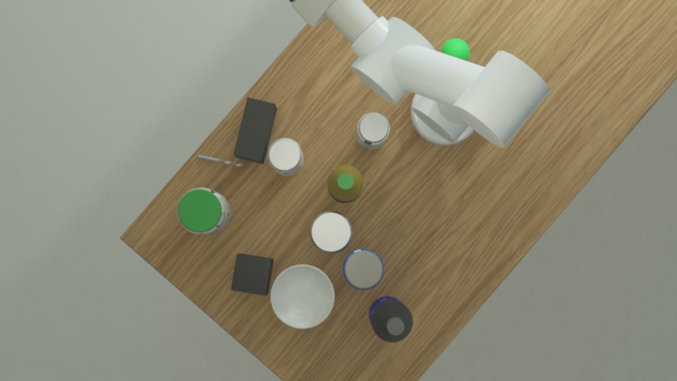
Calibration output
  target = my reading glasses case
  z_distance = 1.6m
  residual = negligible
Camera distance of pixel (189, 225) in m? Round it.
2m

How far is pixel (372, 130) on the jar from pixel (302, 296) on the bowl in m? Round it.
0.4m

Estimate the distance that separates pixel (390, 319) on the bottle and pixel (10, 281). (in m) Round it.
1.3m

